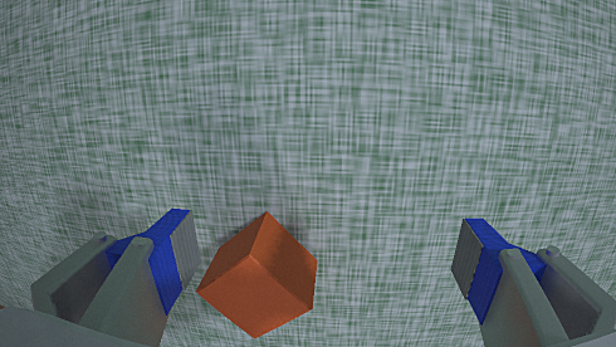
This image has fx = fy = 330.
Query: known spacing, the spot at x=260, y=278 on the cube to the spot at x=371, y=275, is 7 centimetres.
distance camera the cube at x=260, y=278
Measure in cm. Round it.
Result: The depth of the cube at x=260, y=278 is 13 centimetres.
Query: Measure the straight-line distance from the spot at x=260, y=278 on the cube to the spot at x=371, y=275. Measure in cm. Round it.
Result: The distance from the spot at x=260, y=278 on the cube to the spot at x=371, y=275 is 7 centimetres.
